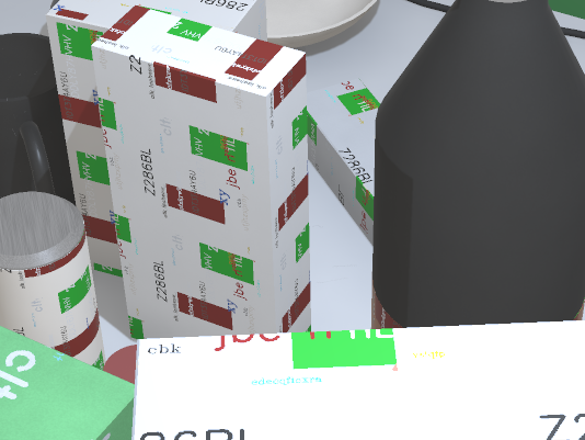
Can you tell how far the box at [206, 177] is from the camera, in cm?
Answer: 69.6 centimeters
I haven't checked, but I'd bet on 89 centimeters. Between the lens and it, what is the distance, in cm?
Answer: 69.6 centimeters
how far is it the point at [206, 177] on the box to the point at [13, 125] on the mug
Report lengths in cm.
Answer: 16.4 centimeters
